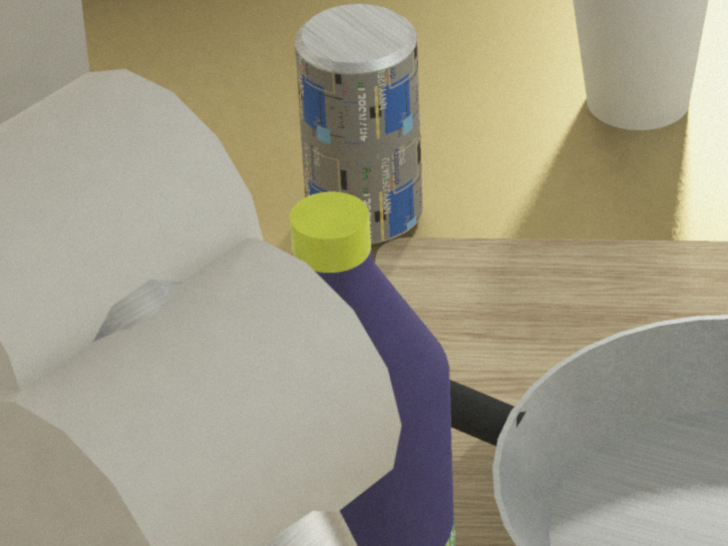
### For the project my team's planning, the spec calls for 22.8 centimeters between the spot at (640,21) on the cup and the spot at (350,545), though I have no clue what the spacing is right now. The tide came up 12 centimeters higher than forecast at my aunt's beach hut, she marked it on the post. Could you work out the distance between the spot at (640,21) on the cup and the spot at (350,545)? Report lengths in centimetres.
about 69.2 cm

